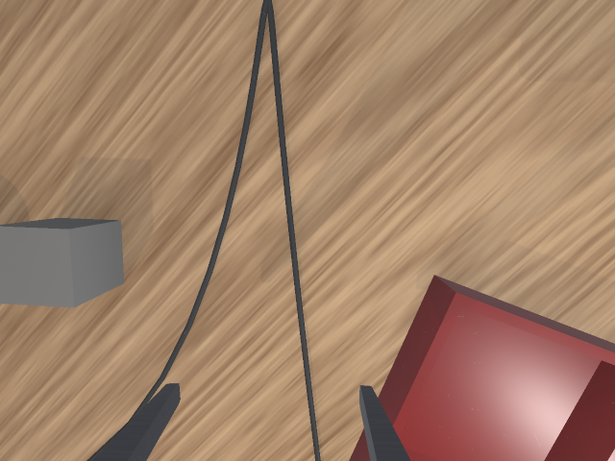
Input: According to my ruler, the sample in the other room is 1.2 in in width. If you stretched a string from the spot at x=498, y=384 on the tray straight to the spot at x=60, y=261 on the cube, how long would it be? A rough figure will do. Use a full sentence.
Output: The 3D distance between the spot at x=498, y=384 on the tray and the spot at x=60, y=261 on the cube comes to 9 in.
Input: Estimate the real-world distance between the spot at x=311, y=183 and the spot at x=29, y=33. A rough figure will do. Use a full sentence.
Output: Measured in 3D, the distance from the spot at x=311, y=183 to the spot at x=29, y=33 is 6 in.
